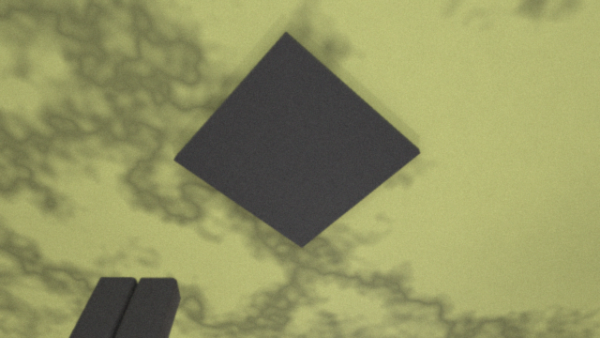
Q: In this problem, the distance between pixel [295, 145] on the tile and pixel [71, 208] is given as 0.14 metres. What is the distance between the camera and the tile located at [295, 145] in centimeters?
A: 23.8 cm
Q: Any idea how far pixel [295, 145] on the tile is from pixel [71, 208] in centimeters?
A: 14 cm
